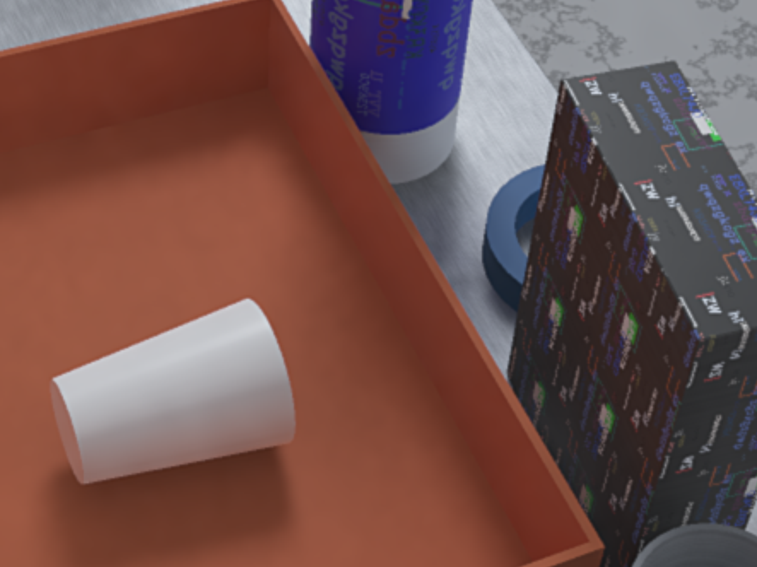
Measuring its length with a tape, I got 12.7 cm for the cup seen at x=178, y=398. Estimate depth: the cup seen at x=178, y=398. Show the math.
Physical size ≈ 12.7 cm (your figure)
Endpoints: (60, 430), (284, 366)
Apparent size = √((284 - 60)² + (430 - 366)²) = 233 px
Focal length ≈ 1910 px
Depth = focal length × physical size / apparent size = 1910 × 12.7 / 233 = 104.1 cm
